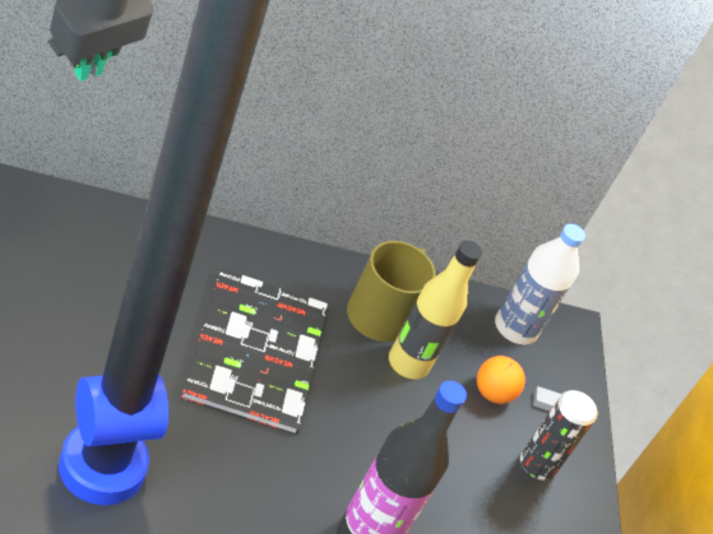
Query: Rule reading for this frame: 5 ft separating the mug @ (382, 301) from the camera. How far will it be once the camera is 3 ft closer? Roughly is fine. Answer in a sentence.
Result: That comes to 2 ft.
